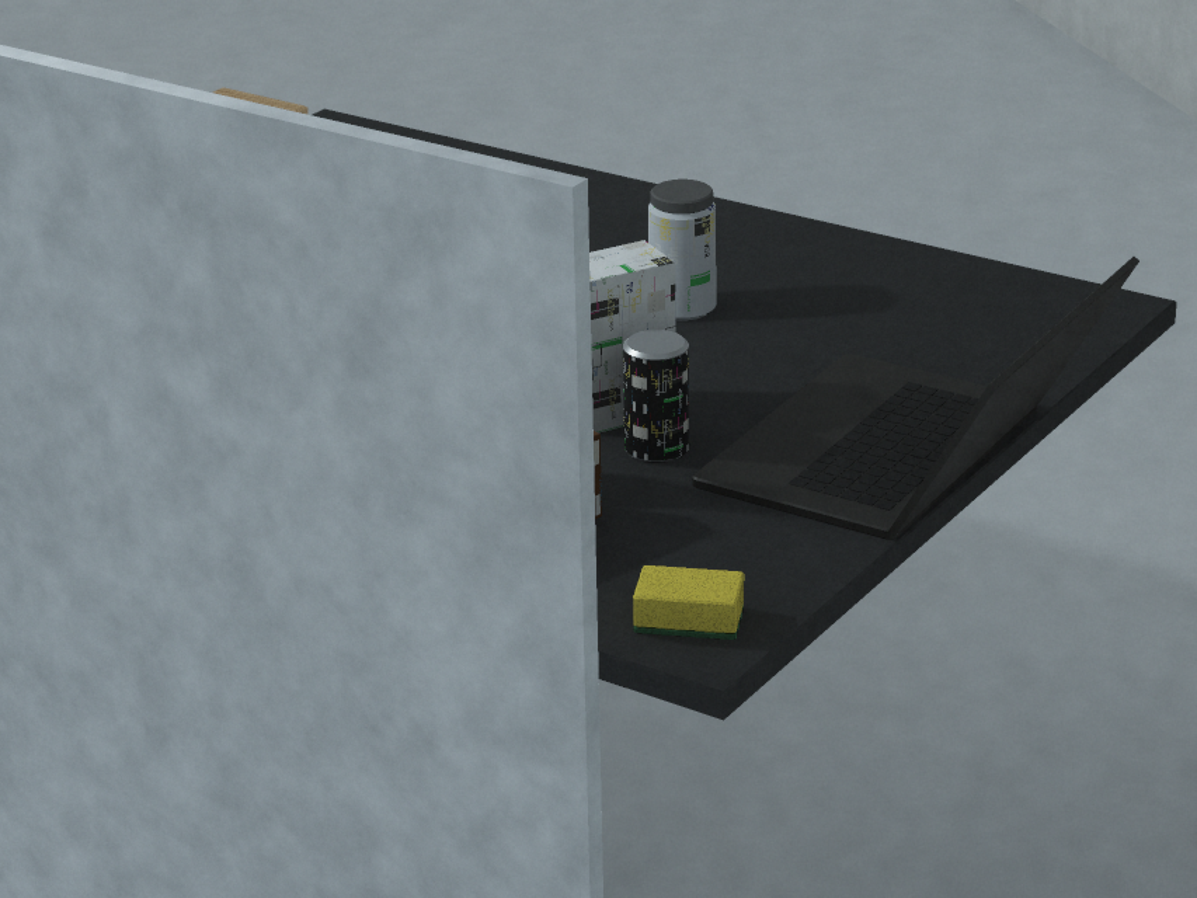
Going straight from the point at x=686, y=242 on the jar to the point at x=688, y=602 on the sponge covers 0.68 metres.
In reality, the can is 0.06 metres wide.
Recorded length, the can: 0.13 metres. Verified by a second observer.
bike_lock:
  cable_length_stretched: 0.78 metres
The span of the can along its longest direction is 0.13 metres.
